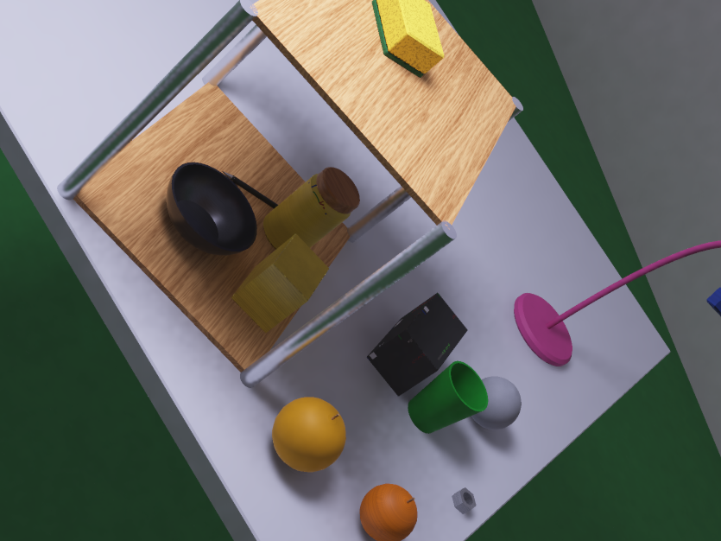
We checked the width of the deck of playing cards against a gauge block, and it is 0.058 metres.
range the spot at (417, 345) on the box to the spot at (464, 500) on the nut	0.194 metres
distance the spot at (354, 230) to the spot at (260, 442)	0.407 metres
